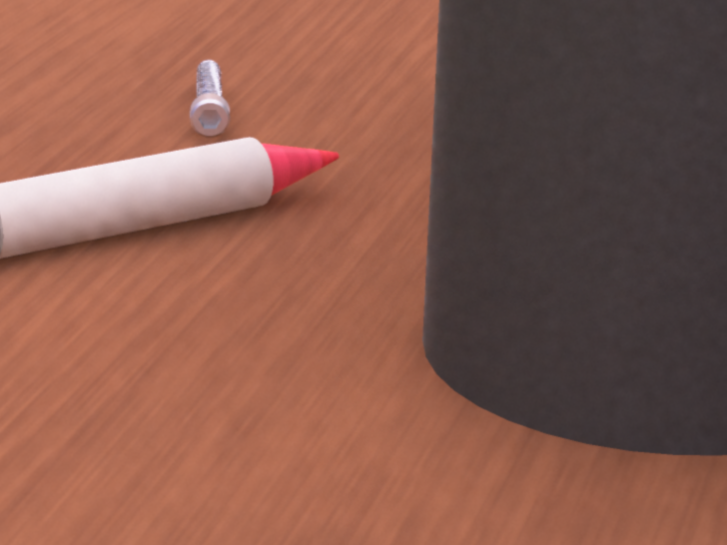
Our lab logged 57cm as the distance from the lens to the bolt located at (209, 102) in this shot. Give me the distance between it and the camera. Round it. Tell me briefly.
Based on your figure, 57cm.
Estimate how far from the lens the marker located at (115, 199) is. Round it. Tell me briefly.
That's 51cm.
